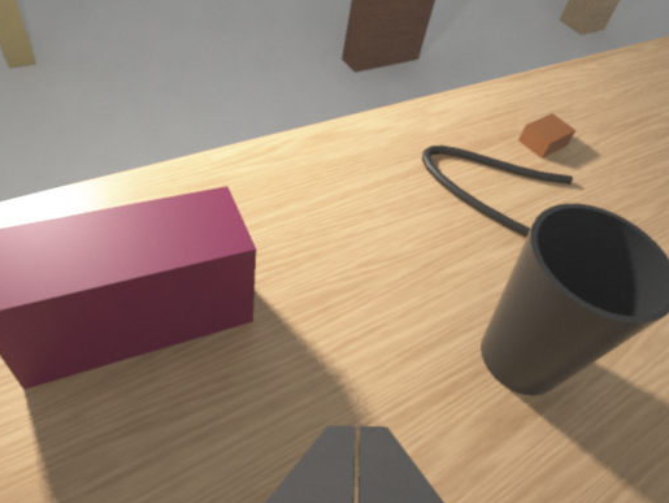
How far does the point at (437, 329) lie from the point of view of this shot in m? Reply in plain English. It's 0.29 metres away.
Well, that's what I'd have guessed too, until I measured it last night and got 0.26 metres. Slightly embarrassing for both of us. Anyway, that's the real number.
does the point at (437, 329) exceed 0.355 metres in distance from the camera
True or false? false
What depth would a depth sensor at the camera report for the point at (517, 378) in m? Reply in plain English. 0.234 metres.
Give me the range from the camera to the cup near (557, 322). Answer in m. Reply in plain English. The depth is 0.193 metres.
